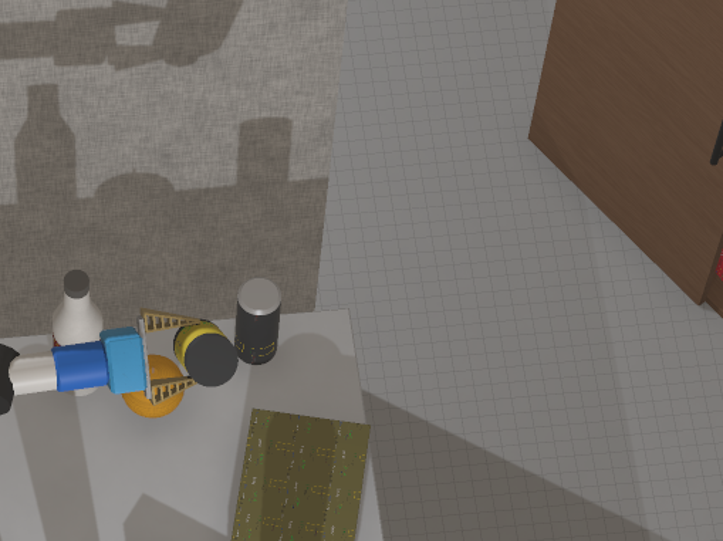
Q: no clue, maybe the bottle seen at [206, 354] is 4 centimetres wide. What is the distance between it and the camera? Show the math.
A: True size ≈ 5.8 cm
Opposite edges: (184, 368), (227, 337)
Apparent size = √((227 - 184)² + (368 - 337)²) = 53 px
Focal length ≈ 3200 px
Distance = focal length · true size / apparent size = 3200 · 5.8 / 53 = 350.2 cm
